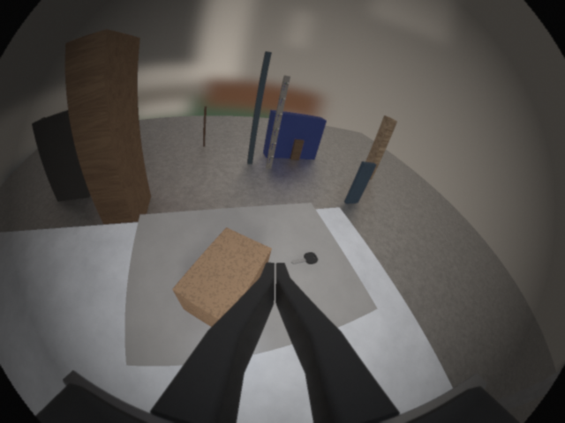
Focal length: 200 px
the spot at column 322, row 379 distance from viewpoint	3.6 cm.
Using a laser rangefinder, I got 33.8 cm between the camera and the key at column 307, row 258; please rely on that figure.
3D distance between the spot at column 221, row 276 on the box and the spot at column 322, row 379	19.9 cm.
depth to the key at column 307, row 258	33.8 cm.
